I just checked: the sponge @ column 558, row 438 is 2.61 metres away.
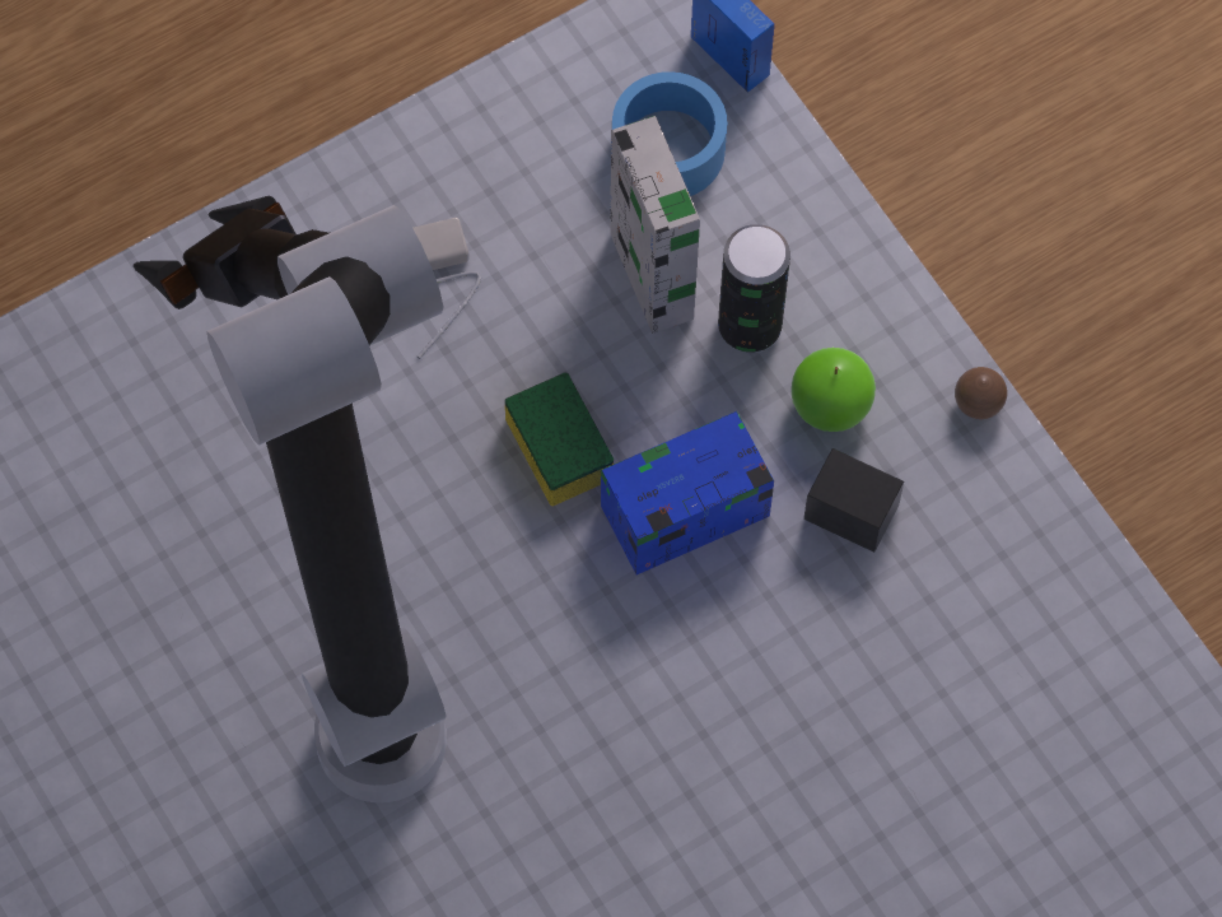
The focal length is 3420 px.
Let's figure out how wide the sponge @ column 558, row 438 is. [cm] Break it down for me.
Depth = 261.0 cm (from the question)
Endpoints: (524, 456), (592, 421)
Apparent span = √((592 - 524)² + (456 - 421)²) = 76 px
Actual span = depth · apparent span / focal length = 261.0 · 76 / 3420 = 5.8 cm
